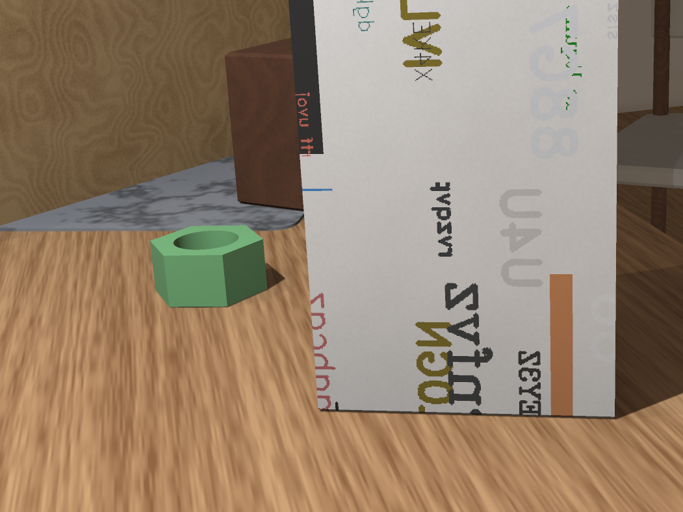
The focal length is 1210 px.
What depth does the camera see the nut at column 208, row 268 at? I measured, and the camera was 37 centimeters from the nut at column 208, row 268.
37 centimeters.
